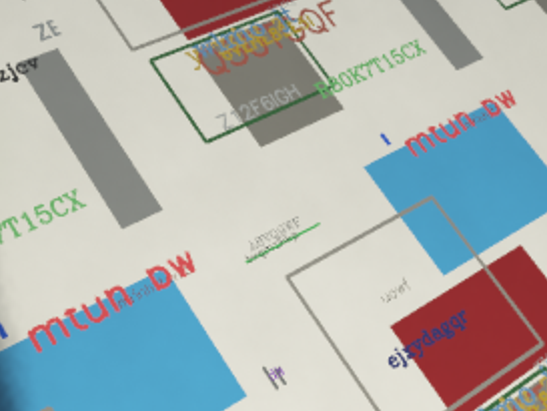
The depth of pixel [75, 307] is 51.5 cm.
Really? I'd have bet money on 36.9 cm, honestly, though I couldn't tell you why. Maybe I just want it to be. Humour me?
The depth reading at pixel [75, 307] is 51.5 cm.
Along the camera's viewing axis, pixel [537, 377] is 60.1 cm out.
